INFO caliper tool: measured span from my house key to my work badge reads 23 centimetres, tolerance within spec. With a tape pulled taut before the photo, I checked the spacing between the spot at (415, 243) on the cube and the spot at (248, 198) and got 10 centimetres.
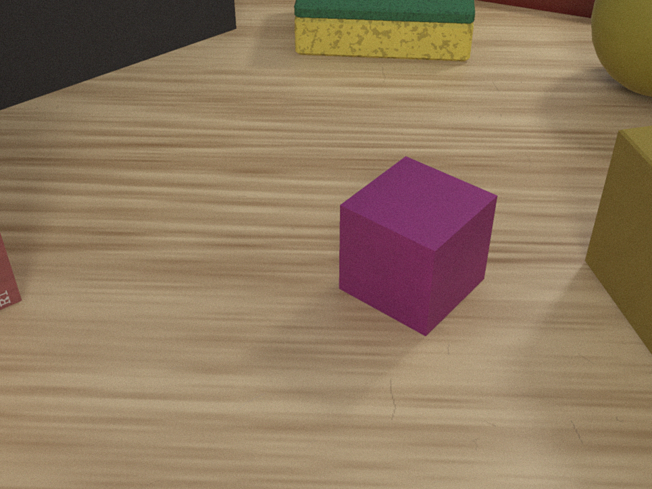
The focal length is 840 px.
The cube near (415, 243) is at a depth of 26 centimetres.
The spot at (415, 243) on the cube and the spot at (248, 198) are 10 centimetres apart.
